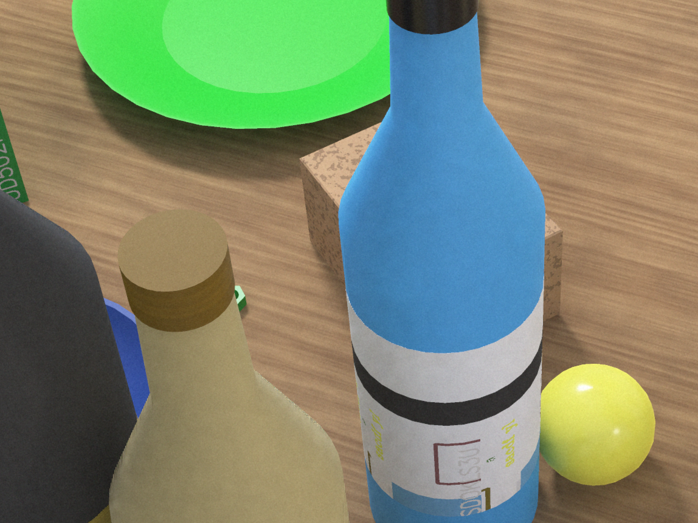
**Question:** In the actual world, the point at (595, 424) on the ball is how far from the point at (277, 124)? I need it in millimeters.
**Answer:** around 266 mm

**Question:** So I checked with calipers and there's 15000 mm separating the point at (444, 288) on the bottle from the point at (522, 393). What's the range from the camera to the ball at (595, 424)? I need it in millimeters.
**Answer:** around 710 mm

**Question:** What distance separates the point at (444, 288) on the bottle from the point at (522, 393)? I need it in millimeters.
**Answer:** It looks closer to 87 mm, so I'd double-check that 15000 mm.

